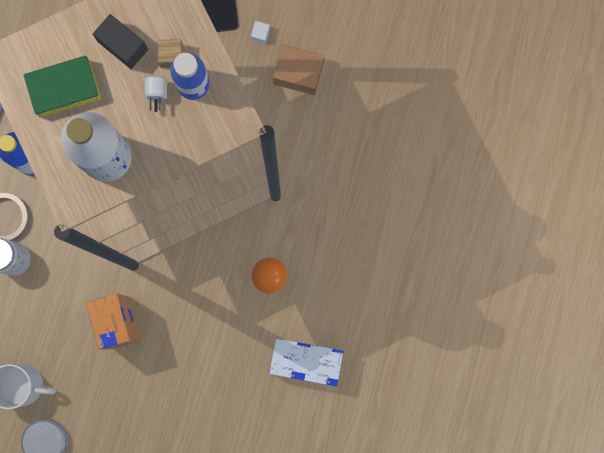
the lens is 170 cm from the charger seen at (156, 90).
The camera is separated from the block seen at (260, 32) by 249 cm.
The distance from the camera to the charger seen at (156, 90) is 170 cm.
